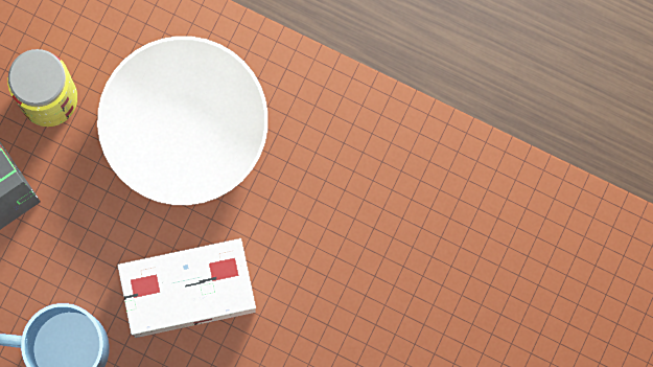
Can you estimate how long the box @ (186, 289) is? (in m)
0.12
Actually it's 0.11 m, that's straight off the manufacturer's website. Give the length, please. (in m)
0.11
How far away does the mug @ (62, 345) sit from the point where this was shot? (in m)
1.78
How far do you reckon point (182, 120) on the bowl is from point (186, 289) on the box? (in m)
0.17
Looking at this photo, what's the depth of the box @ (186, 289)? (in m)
1.74
